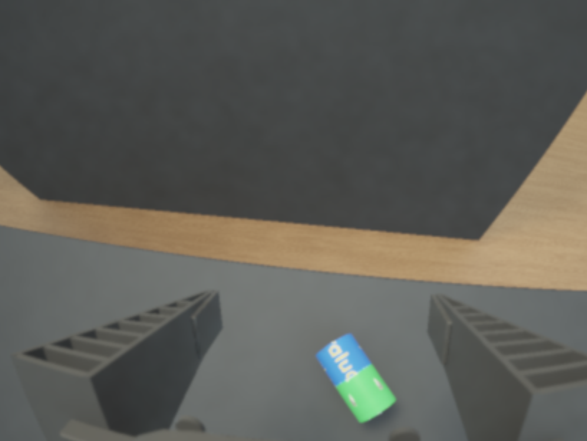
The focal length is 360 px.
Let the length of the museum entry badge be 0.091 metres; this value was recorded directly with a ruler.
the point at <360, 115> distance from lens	0.569 metres
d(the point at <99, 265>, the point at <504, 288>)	0.319 metres
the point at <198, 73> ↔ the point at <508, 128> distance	0.512 metres
